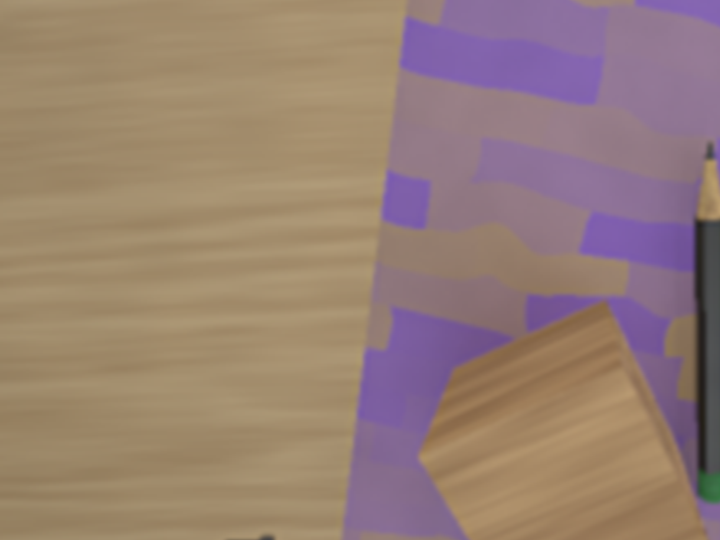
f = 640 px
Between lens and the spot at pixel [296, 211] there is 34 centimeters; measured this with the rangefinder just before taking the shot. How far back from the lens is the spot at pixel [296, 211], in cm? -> 34 cm.
